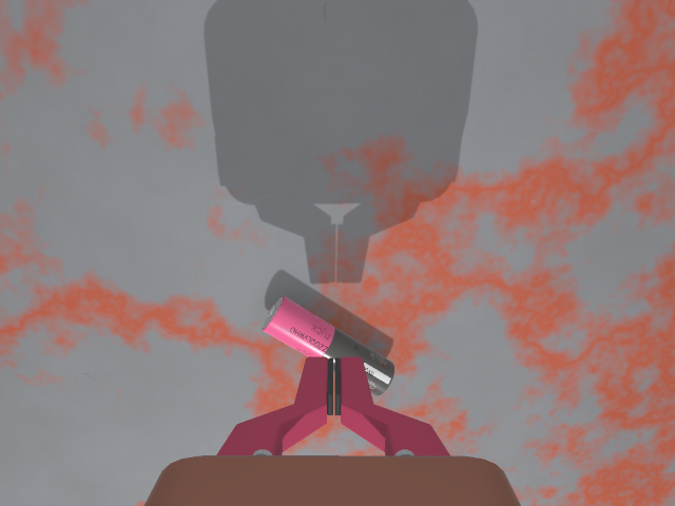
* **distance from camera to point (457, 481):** 72mm.
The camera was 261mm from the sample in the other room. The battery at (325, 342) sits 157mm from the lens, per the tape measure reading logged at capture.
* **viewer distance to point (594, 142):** 149mm.
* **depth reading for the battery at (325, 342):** 157mm.
